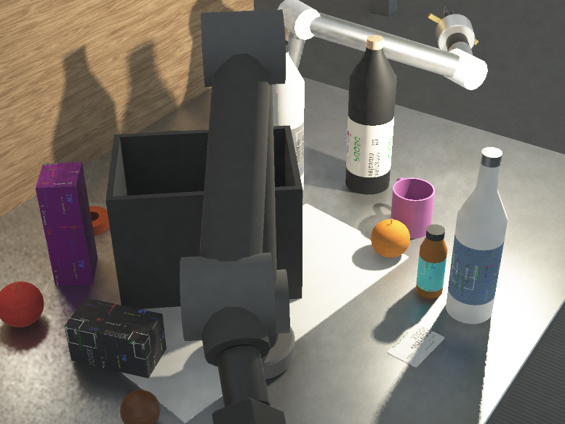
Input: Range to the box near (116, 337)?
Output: around 130.5 centimetres
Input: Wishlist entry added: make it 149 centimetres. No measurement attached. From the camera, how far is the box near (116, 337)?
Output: around 130.5 centimetres
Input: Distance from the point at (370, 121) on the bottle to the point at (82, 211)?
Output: around 55.6 centimetres
